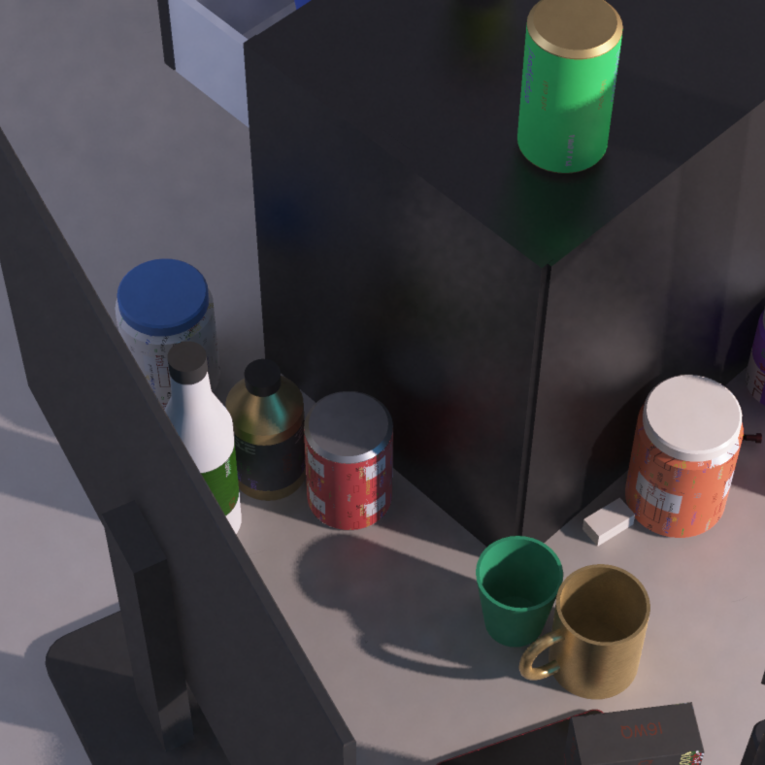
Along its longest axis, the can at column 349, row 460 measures 0.12 m.
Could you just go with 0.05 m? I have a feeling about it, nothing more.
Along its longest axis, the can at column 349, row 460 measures 0.12 m.
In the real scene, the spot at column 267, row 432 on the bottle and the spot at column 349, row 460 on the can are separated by 0.08 m, point to point.
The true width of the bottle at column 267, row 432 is 0.06 m.
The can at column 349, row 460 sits 1.65 m from the camera.
